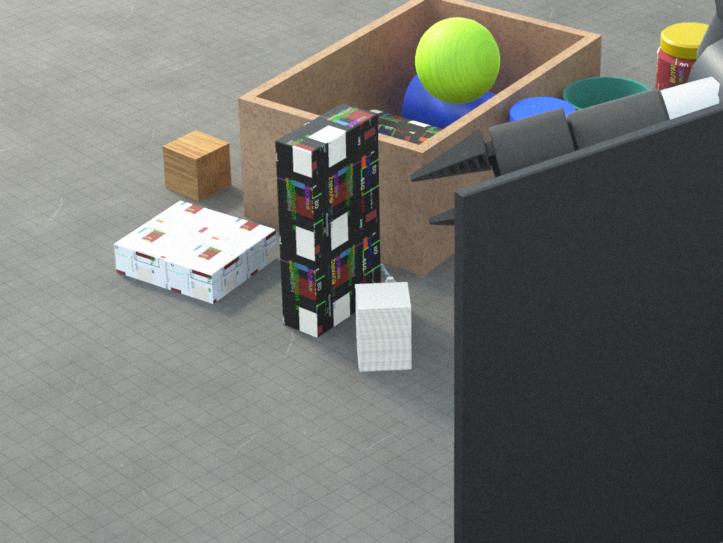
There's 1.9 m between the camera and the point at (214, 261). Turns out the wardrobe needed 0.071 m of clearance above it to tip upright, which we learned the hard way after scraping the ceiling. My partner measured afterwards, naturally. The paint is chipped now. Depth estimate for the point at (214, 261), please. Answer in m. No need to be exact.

1.9 m

